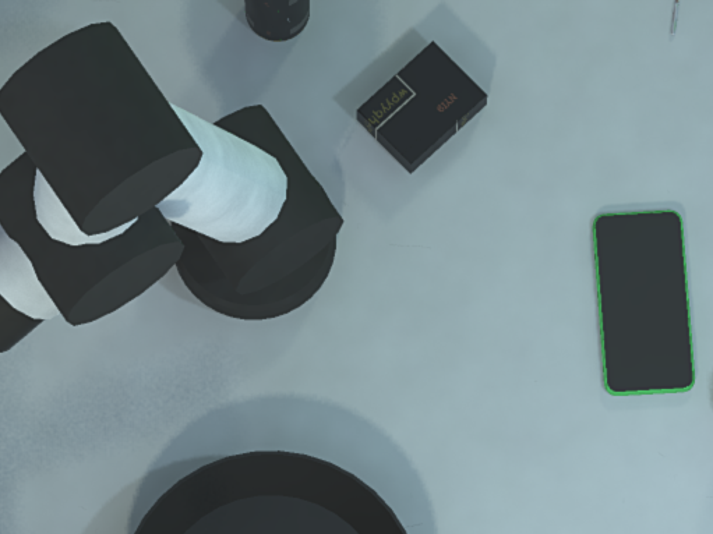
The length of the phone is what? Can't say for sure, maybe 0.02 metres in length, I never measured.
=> 0.15 metres
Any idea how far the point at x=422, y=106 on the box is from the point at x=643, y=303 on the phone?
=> 0.24 metres
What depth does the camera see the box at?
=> 3.71 metres
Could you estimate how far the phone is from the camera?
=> 3.69 metres
